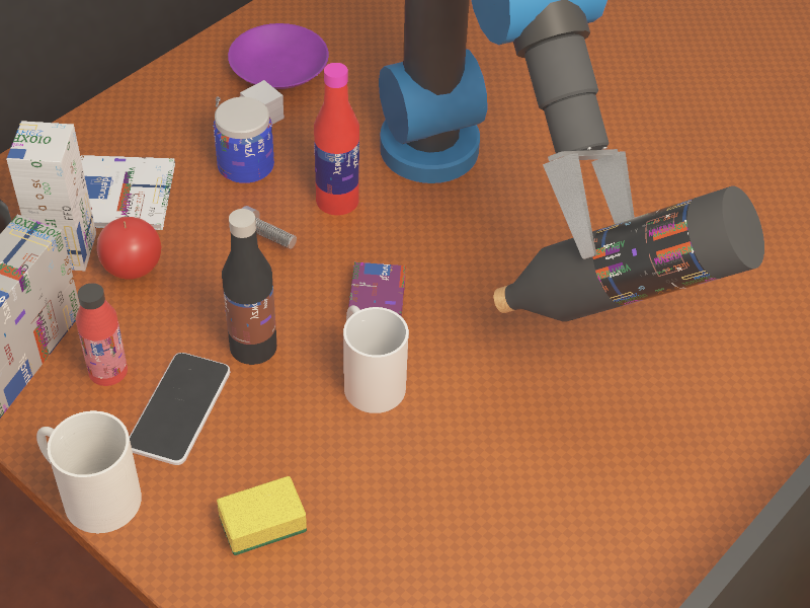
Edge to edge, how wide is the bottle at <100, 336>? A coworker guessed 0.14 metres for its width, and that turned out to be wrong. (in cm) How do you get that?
Depth ≈ 159.9 cm
Opposite edges: (80, 338), (119, 330)
Size in the image = √((119 - 80)² + (338 - 330)²) = 40 px
Focal length ≈ 1350 px
Physical size = depth × size in the image / focal length = 159.9 × 40 / 1350 = 4.7 cm
